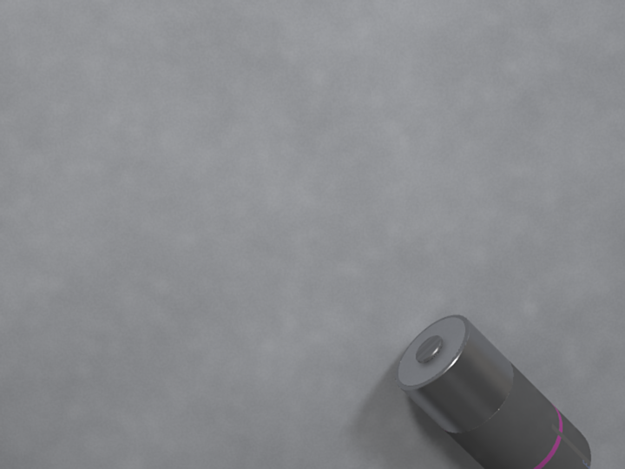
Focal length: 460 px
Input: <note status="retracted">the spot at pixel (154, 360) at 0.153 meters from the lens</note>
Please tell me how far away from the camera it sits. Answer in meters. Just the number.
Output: 0.175
